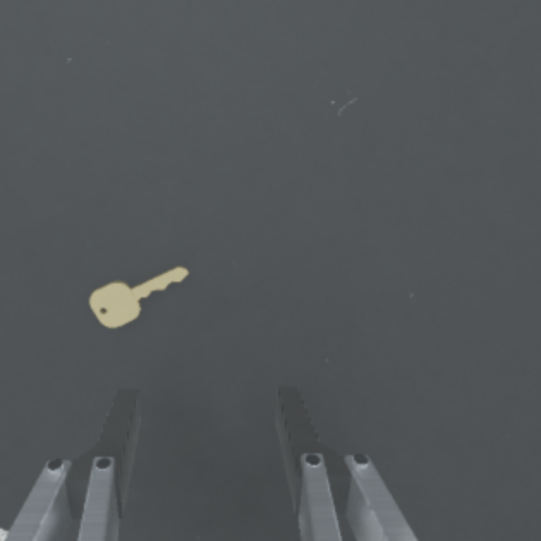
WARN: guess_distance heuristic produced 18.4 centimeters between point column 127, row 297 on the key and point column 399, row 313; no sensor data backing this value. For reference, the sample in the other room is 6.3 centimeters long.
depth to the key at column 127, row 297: 23.3 centimeters.
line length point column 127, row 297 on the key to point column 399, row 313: 15.6 centimeters.
